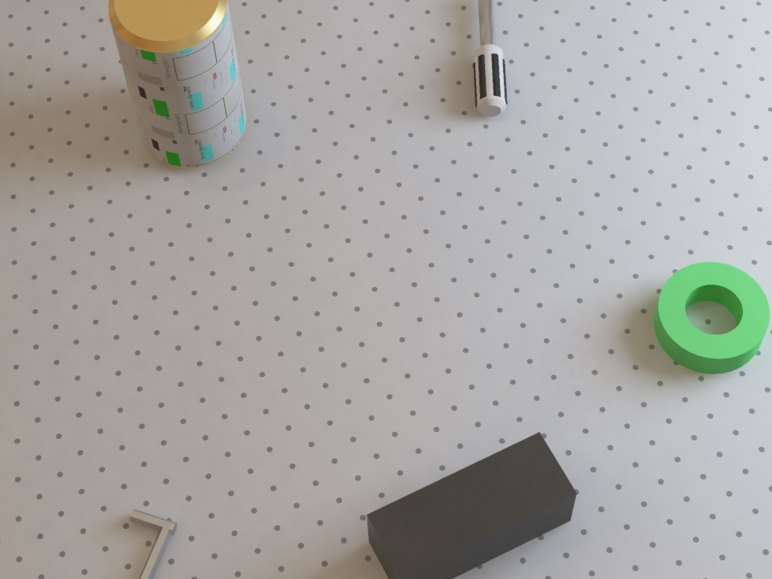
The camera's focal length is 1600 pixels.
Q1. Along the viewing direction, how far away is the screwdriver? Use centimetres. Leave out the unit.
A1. 98

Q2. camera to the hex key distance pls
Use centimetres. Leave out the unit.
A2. 85

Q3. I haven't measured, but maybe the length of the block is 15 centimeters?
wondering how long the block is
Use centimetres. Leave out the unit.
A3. 11

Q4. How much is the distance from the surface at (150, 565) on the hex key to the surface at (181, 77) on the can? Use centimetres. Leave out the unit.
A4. 27

